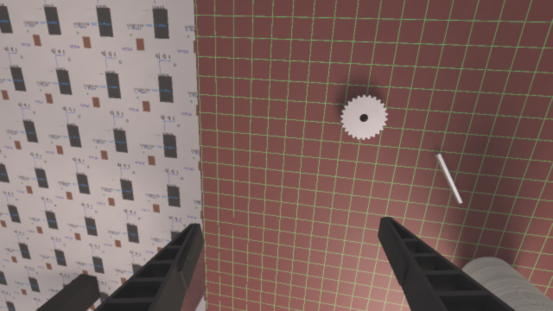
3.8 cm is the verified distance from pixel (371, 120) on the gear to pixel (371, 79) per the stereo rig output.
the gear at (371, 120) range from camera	24.7 cm
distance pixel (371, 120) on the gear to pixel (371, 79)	3.8 cm
